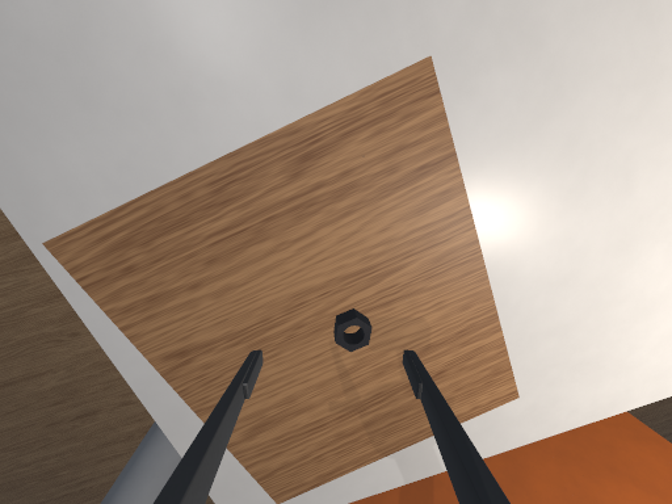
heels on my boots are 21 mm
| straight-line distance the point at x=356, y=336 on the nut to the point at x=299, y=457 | 177 mm |
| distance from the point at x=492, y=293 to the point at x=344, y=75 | 242 mm |
